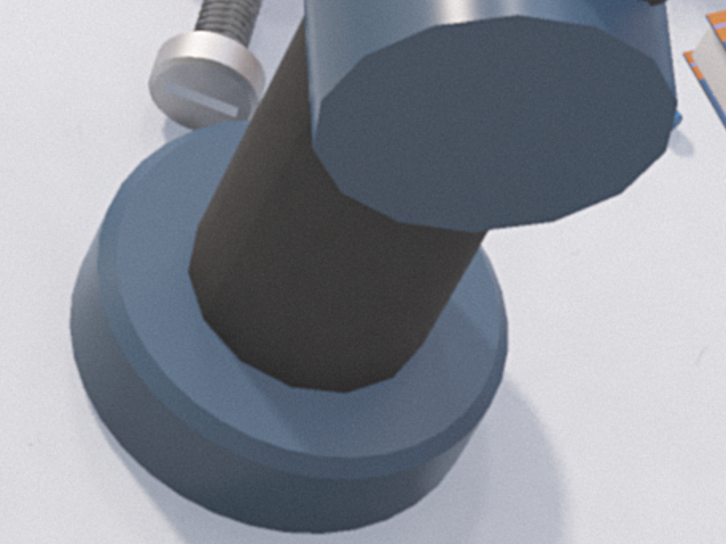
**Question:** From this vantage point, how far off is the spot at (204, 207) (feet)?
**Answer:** 4.3

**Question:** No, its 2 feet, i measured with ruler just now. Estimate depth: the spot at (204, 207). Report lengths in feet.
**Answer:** 2

